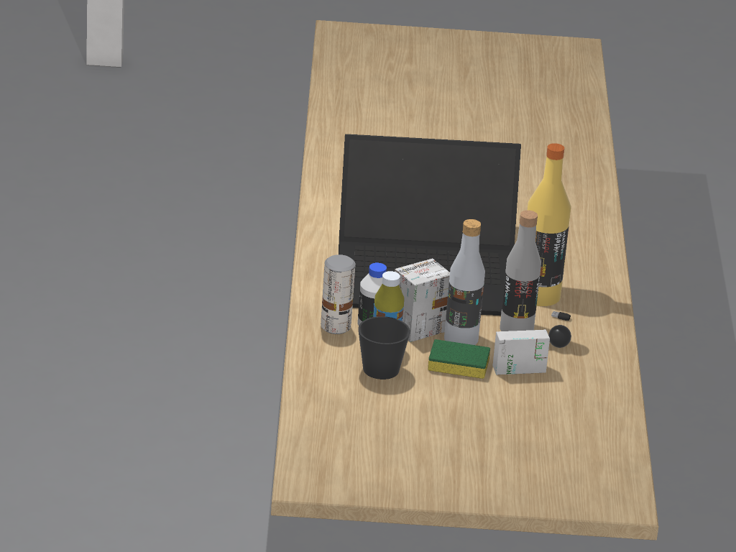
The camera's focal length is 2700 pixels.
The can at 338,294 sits 4.64 m from the camera.
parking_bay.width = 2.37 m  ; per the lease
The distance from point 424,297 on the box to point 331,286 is 0.16 m.
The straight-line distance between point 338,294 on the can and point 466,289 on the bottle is 0.22 m.
